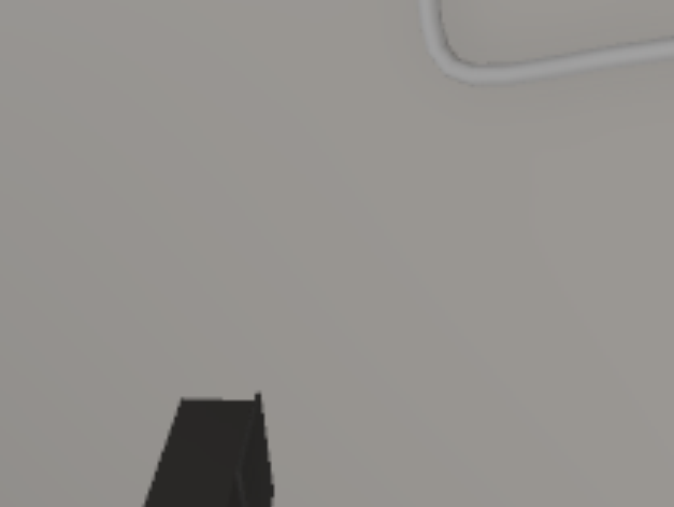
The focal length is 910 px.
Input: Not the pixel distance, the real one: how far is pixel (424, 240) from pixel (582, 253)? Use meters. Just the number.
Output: 0.035
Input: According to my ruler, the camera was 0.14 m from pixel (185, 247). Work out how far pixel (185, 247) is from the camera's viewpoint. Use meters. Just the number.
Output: 0.14
